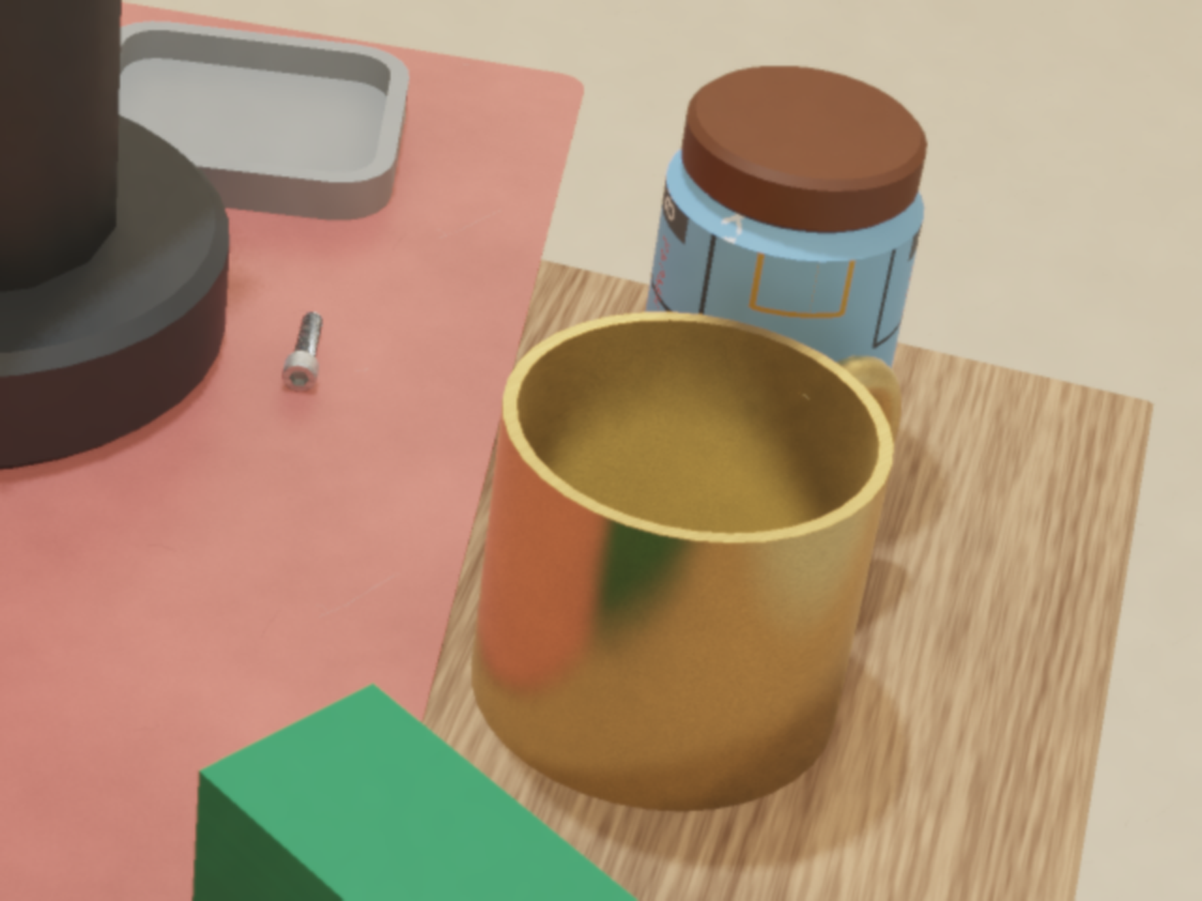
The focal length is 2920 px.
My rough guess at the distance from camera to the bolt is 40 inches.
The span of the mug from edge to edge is 3.3 inches.
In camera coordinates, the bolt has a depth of 30 inches.
